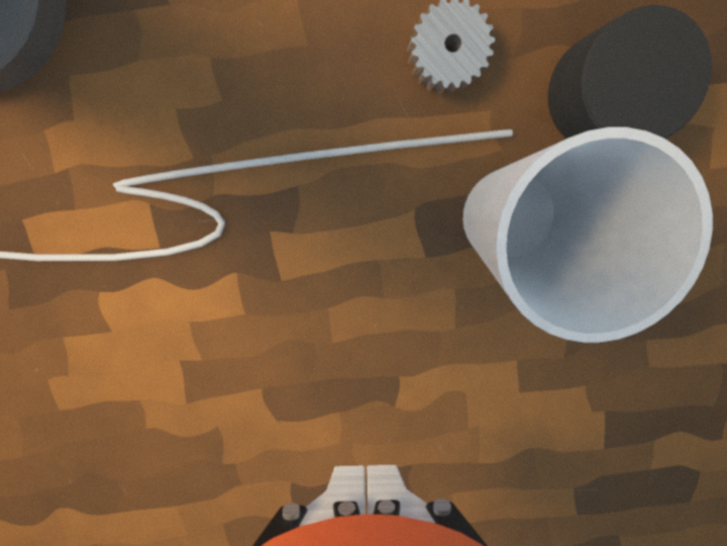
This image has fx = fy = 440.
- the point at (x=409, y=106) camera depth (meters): 0.21
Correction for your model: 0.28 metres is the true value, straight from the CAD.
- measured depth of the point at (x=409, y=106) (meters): 0.28
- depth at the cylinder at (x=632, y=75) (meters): 0.24
